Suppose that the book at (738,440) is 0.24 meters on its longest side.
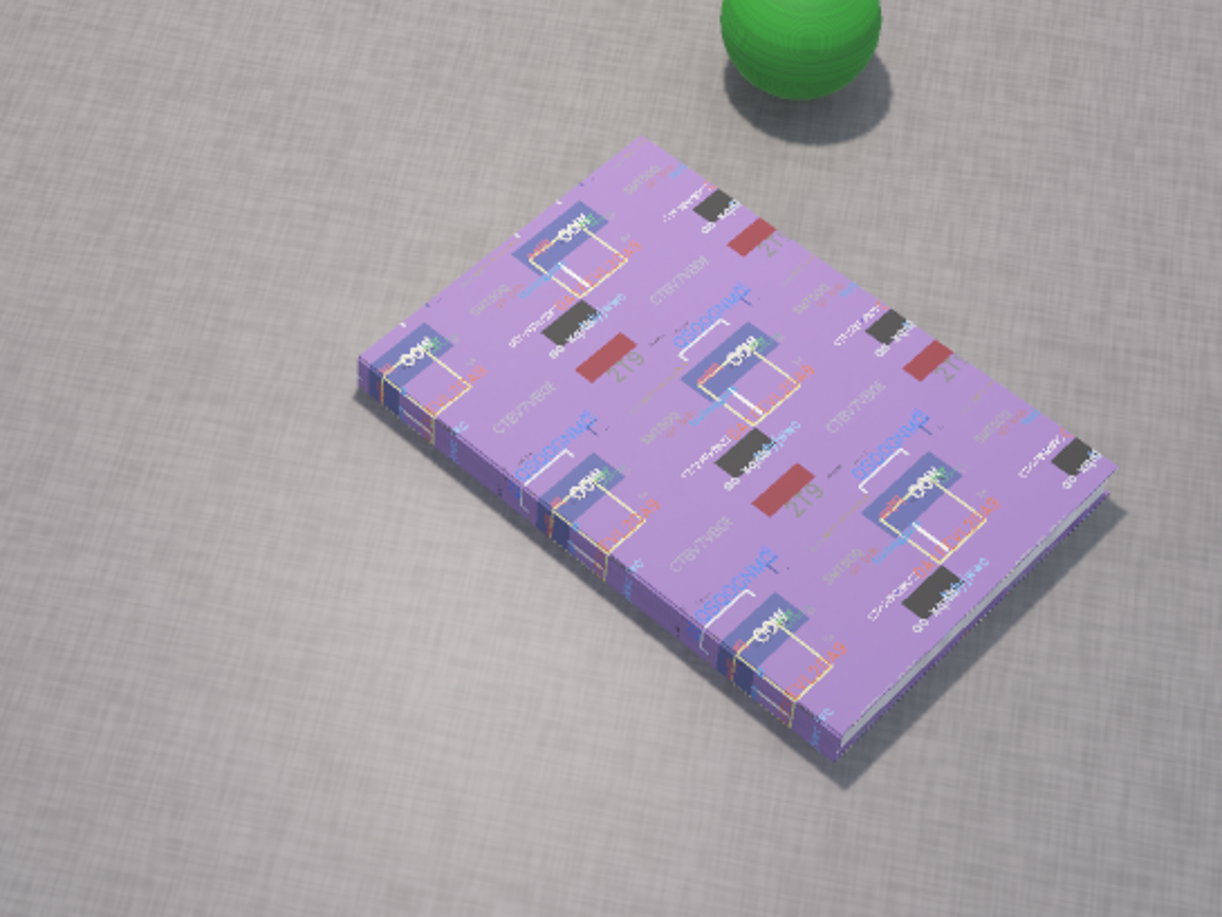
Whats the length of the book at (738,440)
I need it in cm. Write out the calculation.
Actual size = 24.0 cm (your figure)
So the length is 24.0 cm.
